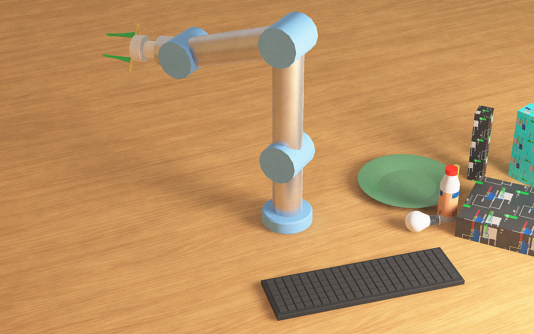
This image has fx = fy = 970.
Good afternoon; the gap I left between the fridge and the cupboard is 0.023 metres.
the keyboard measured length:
0.4 metres.
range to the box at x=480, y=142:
2.5 metres.
